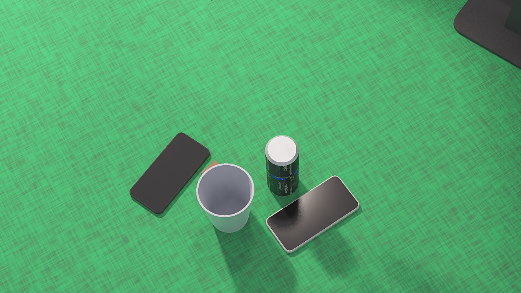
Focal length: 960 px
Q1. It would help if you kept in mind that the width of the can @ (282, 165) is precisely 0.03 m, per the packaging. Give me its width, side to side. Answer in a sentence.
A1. Edge to edge, the can @ (282, 165) spans 0.03 m.

